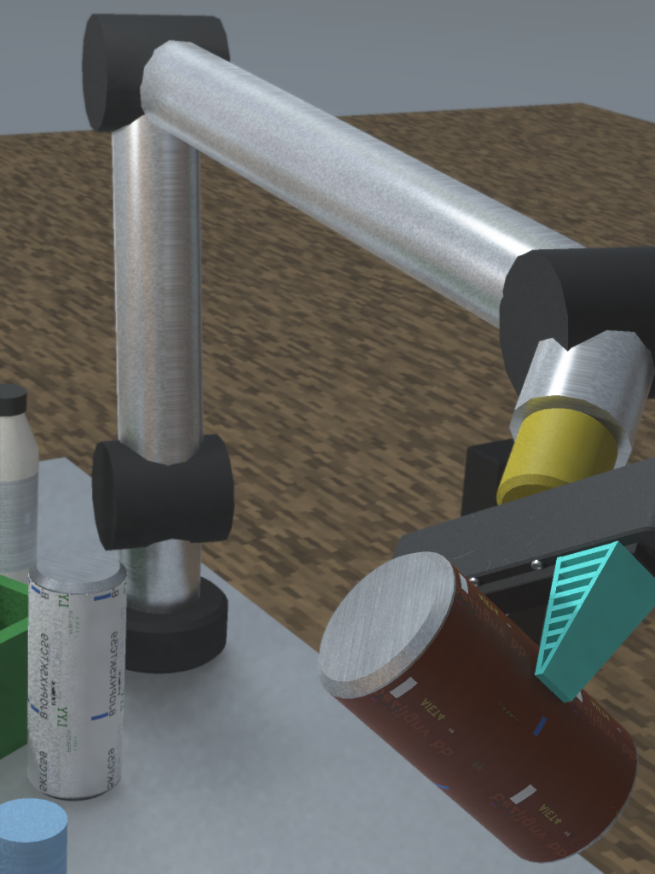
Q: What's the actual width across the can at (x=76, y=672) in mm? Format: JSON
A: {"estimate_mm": 52}
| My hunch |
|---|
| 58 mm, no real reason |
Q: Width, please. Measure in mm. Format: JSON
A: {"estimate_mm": 52}
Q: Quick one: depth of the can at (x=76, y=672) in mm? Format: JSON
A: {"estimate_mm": 964}
